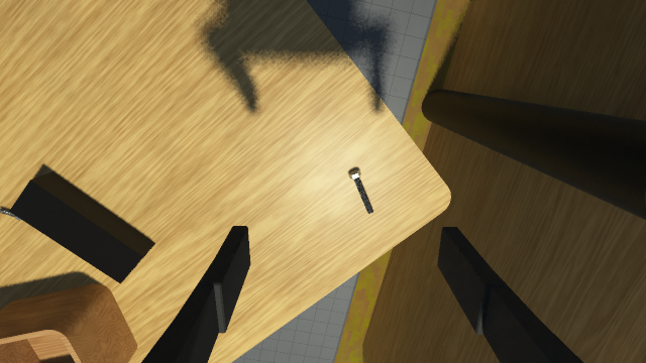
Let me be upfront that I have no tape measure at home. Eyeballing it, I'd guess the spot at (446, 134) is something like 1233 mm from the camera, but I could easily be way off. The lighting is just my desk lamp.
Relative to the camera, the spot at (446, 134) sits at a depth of 821 mm.
